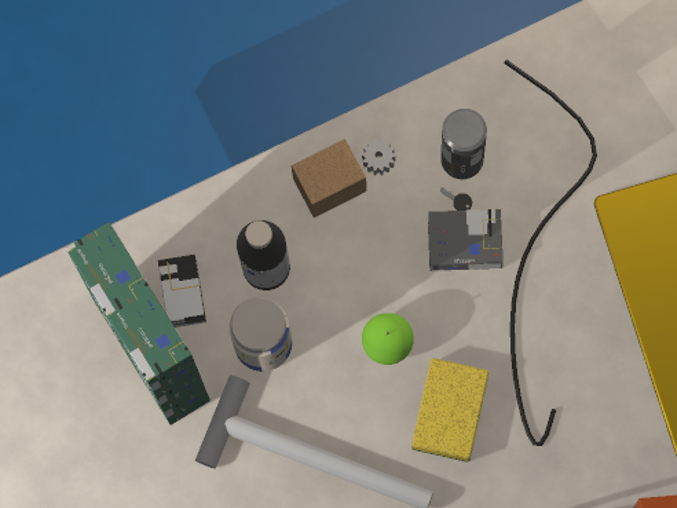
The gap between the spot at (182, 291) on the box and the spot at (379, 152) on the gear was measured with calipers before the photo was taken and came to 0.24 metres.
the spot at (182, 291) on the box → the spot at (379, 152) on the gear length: 0.24 metres
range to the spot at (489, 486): 2.5 metres
